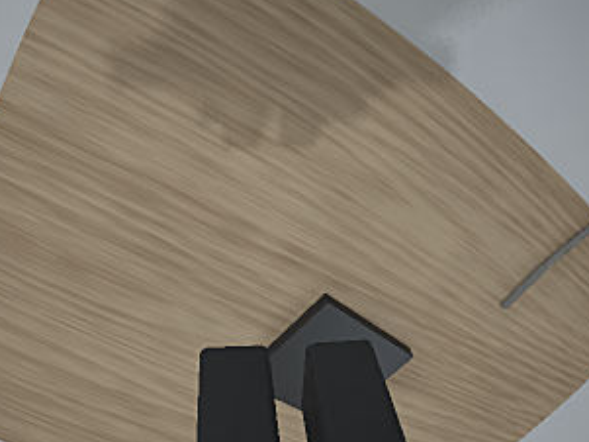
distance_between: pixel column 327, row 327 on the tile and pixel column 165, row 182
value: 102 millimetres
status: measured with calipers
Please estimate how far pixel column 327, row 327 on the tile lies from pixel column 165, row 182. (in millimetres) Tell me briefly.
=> 102 millimetres, going by the figure you gave.
